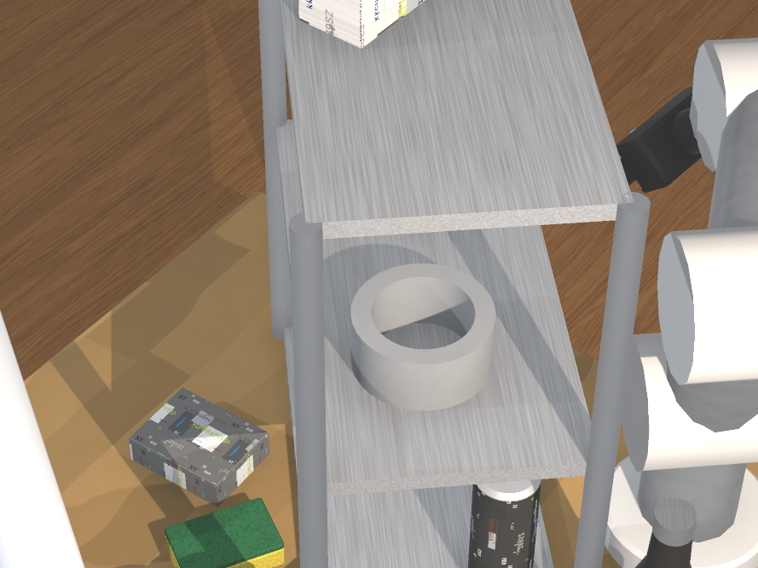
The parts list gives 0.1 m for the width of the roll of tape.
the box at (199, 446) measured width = 0.1 m
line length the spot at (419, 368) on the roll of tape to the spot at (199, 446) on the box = 0.4 m
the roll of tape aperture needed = 0.1 m
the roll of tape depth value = 1.3 m
